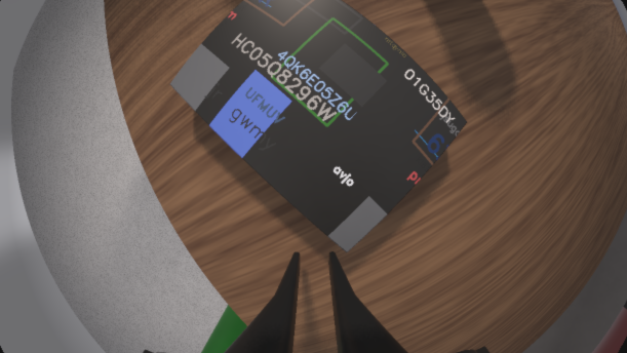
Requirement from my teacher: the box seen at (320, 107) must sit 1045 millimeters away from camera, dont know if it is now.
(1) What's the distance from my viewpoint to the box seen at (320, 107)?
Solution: I'd say 116 millimeters.
